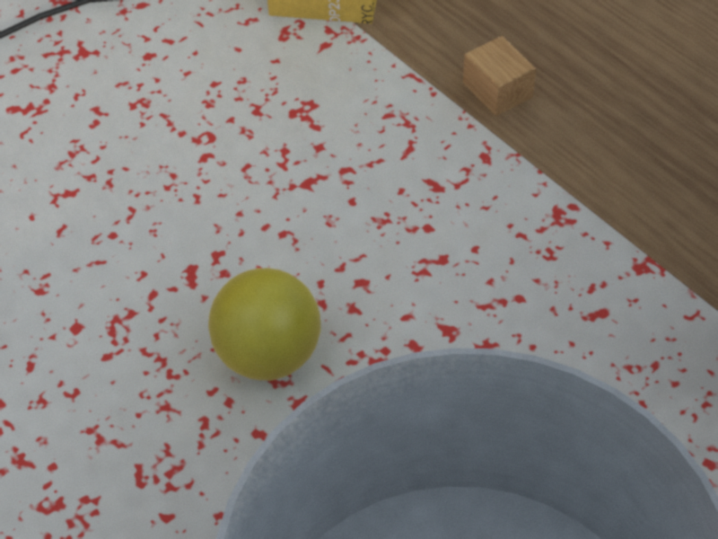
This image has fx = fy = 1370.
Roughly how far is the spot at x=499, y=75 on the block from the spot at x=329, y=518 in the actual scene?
293 millimetres.
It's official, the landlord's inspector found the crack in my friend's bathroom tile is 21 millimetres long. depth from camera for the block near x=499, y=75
798 millimetres.
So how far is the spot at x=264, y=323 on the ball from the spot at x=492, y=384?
128 millimetres.
